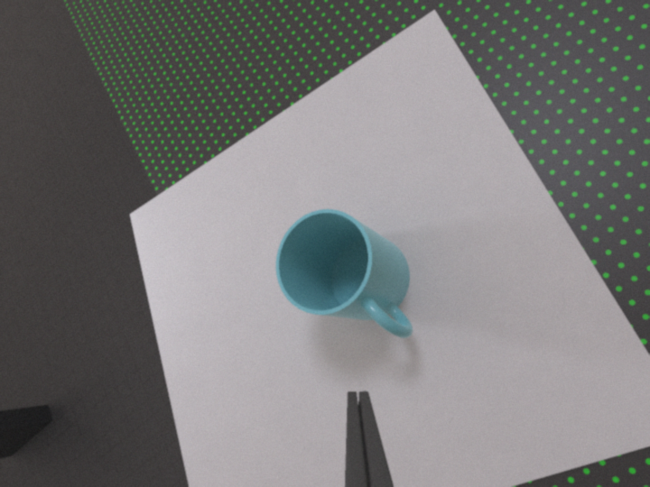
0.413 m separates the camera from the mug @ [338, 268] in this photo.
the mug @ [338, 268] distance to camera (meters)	0.413
